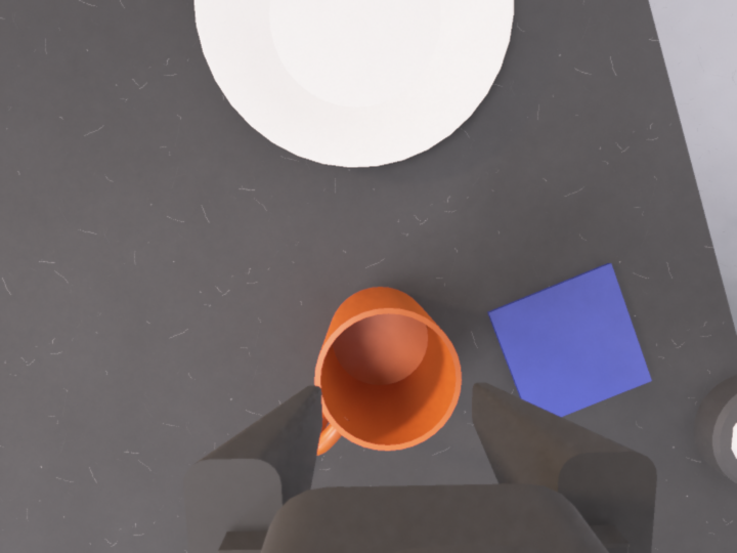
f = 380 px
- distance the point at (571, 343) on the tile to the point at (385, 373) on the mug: 14.9 cm
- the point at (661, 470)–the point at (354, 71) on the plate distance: 40.3 cm
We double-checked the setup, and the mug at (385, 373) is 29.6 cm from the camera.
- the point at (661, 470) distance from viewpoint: 31.2 cm
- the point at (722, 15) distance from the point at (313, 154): 51.9 cm
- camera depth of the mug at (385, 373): 29.6 cm
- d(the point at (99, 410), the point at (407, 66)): 34.9 cm
